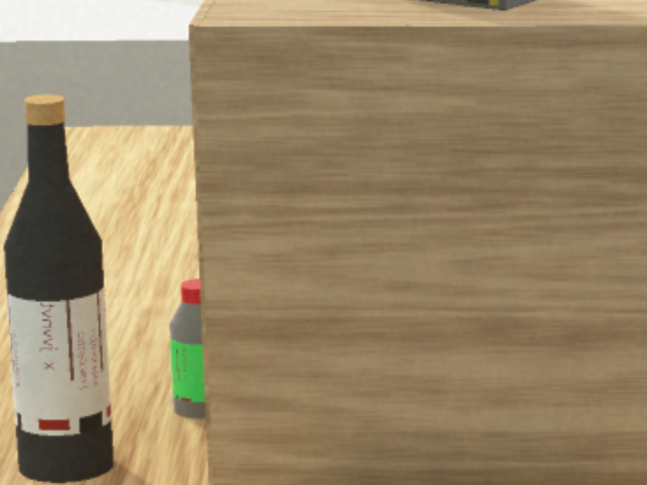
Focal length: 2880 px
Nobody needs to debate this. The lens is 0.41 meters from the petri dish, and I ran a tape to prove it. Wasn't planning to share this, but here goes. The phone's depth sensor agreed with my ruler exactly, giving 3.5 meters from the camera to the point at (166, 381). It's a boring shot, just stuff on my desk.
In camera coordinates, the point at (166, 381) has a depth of 3.5 meters.
